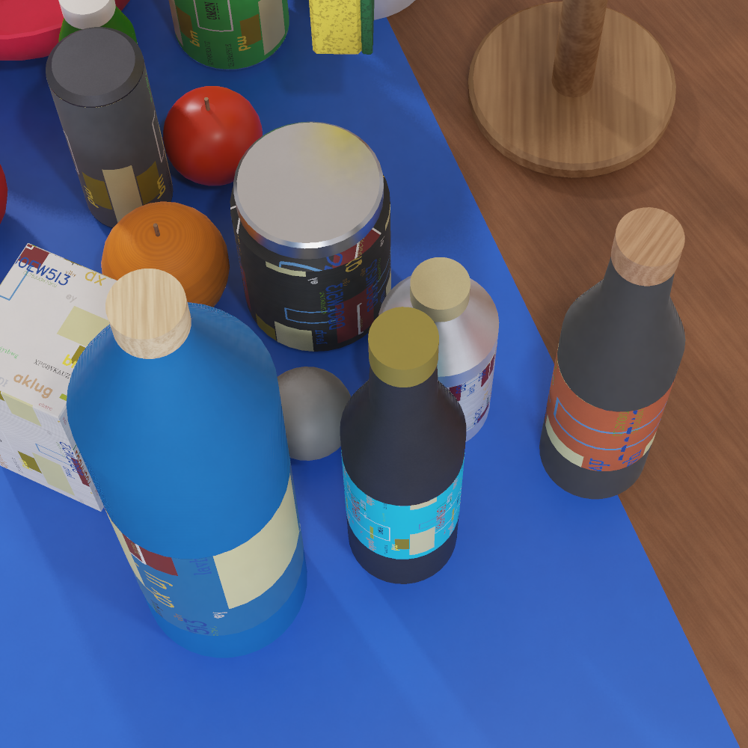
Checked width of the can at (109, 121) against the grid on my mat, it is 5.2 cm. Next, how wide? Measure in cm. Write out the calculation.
Actual size ≈ 5.2 cm (given)
Answer: 5.2 cm
